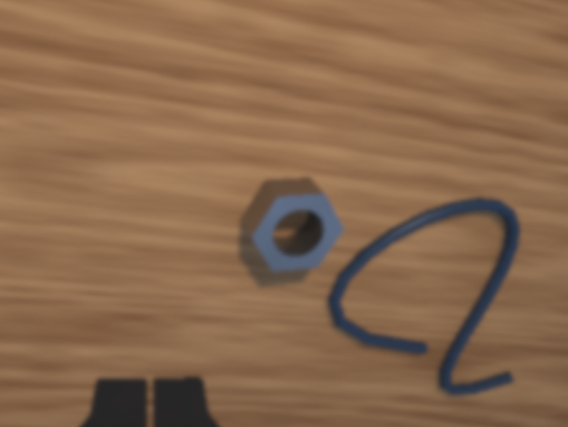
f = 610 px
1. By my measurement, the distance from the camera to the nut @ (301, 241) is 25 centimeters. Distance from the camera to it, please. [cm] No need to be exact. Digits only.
25
